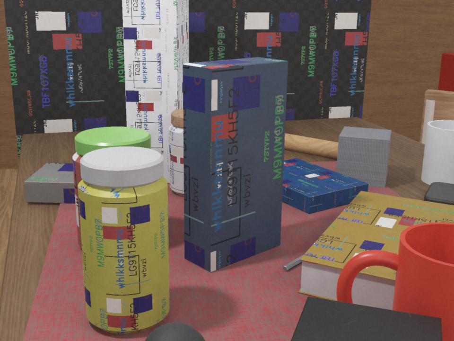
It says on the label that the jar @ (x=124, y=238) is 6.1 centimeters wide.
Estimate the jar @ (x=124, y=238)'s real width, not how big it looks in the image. 6.1 centimeters, going by the figure you gave.
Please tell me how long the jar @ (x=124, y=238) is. 13.5 centimeters.
